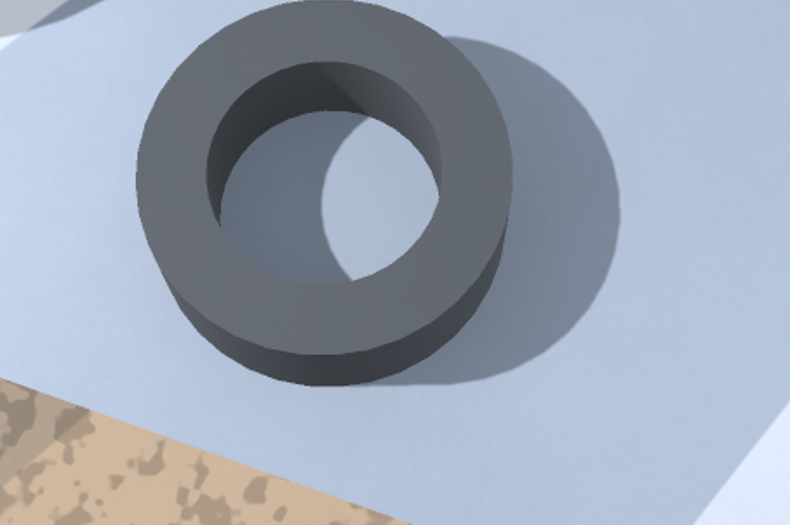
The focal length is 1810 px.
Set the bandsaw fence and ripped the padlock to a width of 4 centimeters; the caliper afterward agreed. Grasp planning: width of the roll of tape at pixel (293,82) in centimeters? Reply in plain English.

5.1 centimeters wide.

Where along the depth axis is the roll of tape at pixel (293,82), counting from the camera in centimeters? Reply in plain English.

Somewhere near 25.6 centimeters.

